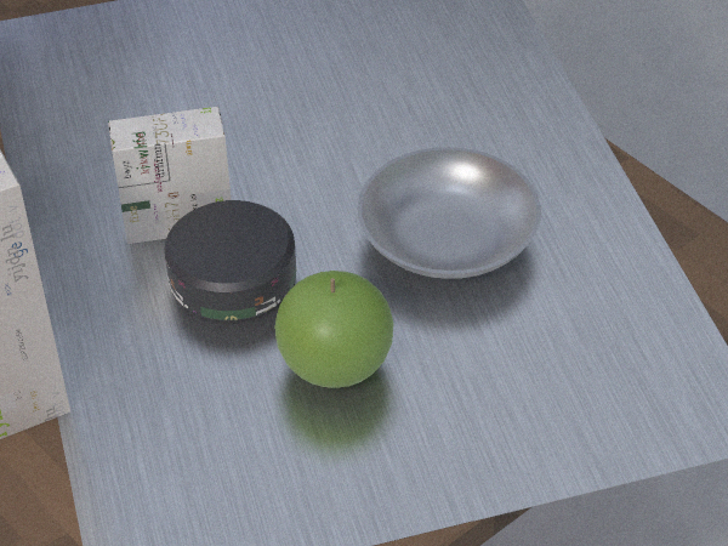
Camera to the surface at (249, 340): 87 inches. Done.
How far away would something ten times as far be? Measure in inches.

870

